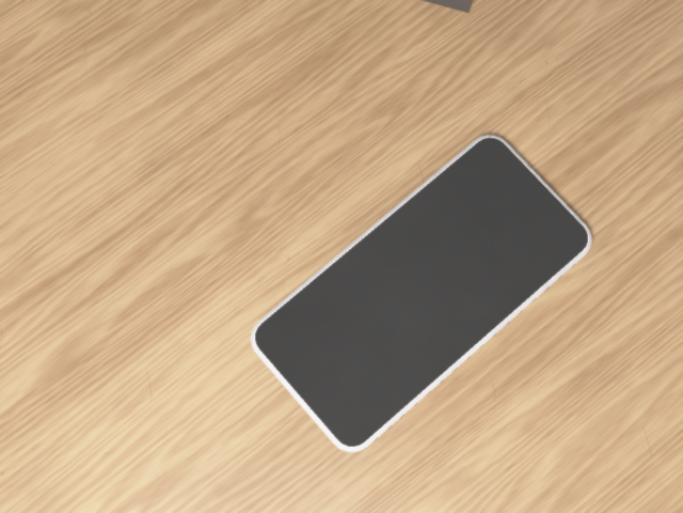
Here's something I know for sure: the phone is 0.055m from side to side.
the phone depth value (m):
0.41
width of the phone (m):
0.055
